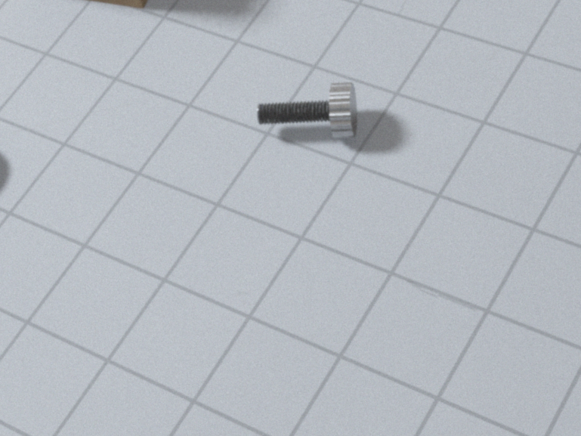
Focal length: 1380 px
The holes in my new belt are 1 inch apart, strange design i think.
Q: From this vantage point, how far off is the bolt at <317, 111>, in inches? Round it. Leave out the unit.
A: 14
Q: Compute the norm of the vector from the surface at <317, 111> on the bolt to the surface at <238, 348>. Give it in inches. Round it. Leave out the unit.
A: 3
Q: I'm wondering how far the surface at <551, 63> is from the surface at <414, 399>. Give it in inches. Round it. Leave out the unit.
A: 4
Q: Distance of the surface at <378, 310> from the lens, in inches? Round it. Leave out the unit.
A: 13
